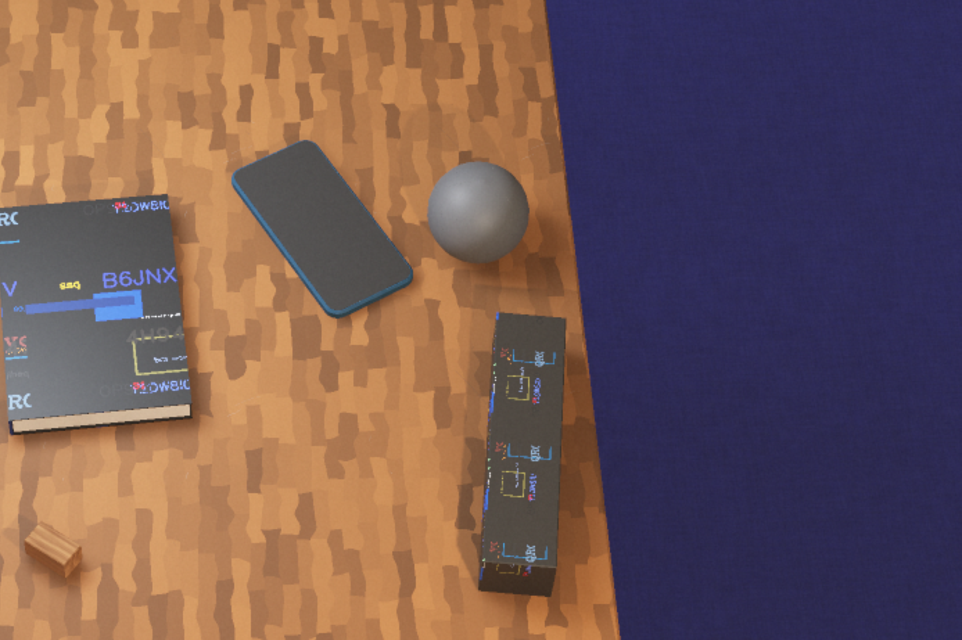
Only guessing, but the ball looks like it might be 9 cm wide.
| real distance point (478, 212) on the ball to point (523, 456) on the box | 18 cm. |
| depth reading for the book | 168 cm. |
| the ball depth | 169 cm. |
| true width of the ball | 7 cm. |
